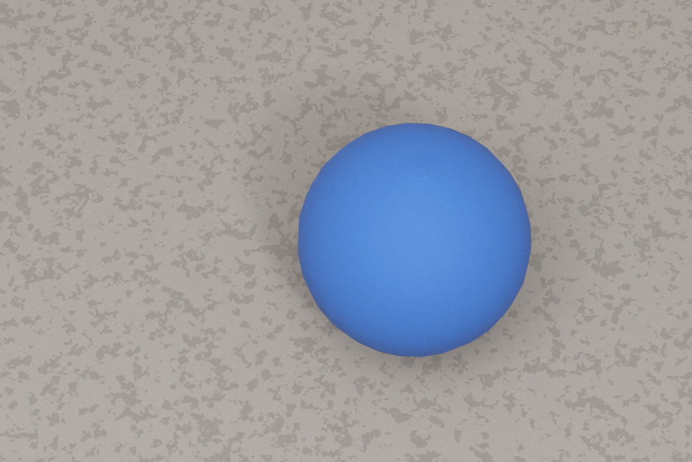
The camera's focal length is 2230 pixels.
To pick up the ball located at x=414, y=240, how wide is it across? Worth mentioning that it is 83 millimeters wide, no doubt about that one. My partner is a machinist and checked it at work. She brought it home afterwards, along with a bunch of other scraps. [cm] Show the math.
Physical span ≈ 8.3 cm (as stated)
Answer: 8.3 cm
